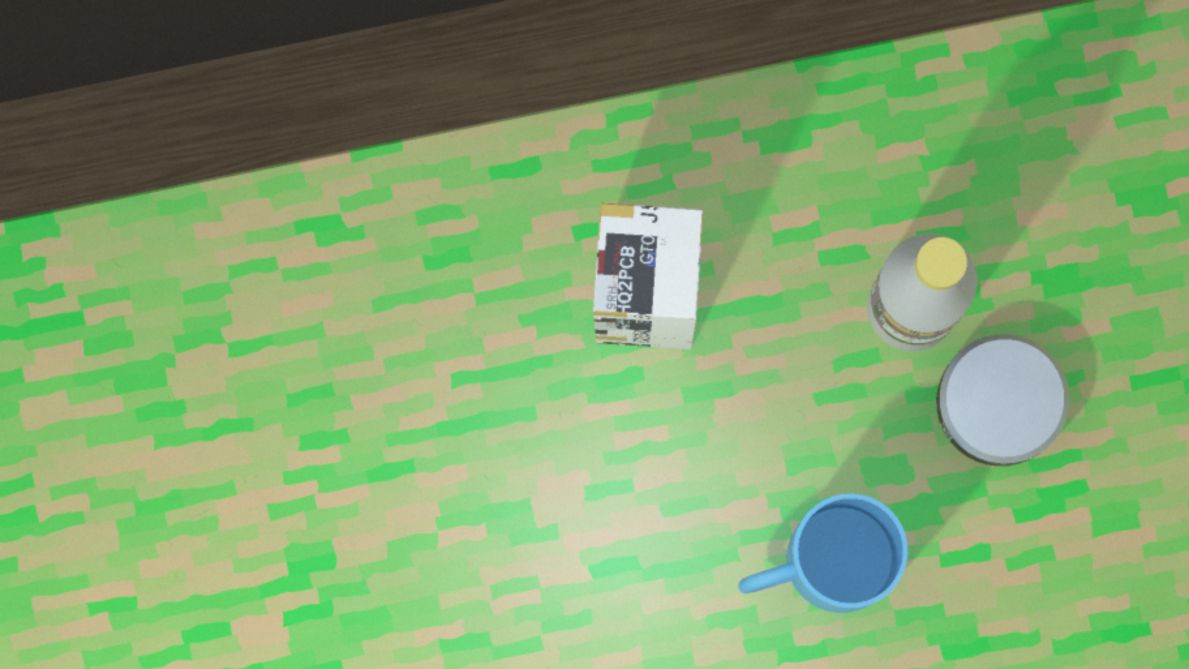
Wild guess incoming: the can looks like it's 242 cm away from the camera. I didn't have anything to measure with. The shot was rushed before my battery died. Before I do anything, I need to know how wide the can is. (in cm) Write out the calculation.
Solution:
Distance ≈ 238.7 cm
Opposite edges: (955, 447), (1048, 354)
Apparent span = √((1048 − 955)² + (447 − 354)²) = 132 px
Focal length ≈ 3650 px
Physical span = distance × apparent span ÷ focal length = 238.7 × 132 ÷ 3650 = 8.6 cm
